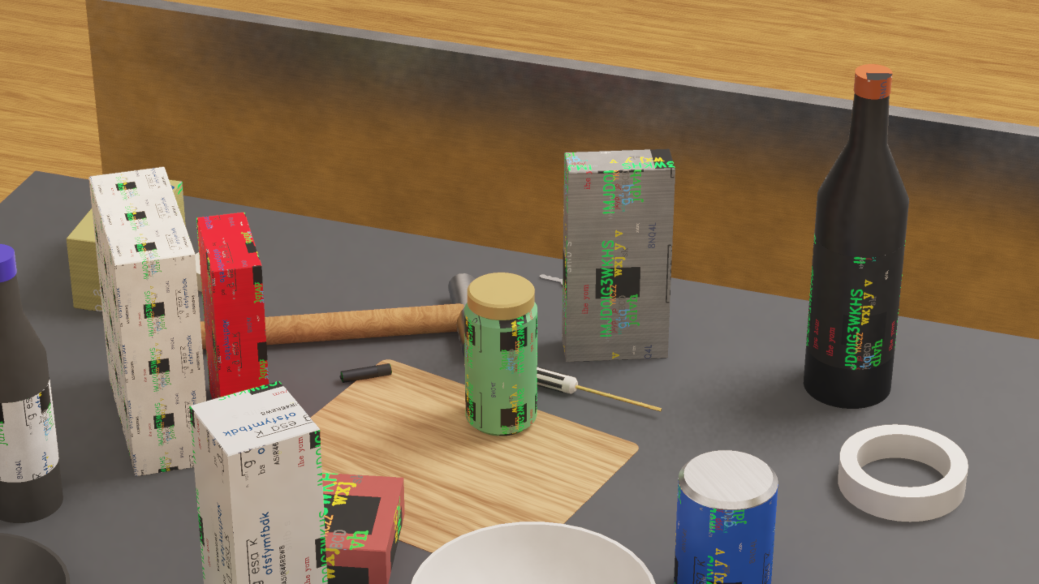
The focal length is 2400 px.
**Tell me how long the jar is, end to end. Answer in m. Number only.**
0.14

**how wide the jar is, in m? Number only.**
0.06

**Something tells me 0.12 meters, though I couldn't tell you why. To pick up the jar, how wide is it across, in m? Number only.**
0.06

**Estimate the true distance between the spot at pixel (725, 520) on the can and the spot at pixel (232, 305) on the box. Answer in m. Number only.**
0.45

